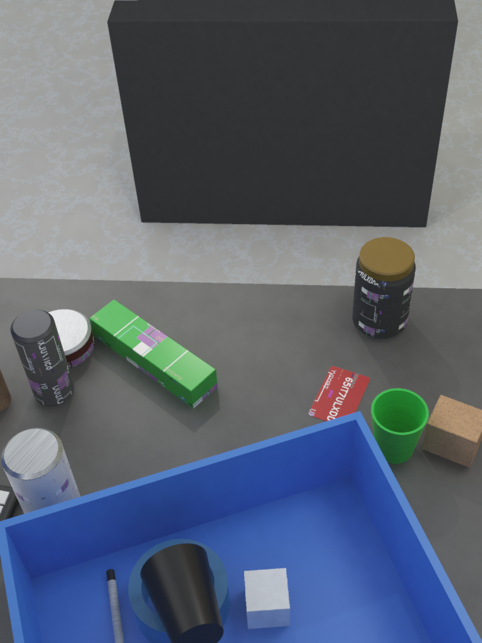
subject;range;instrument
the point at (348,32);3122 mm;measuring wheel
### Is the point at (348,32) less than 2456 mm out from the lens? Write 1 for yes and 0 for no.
0

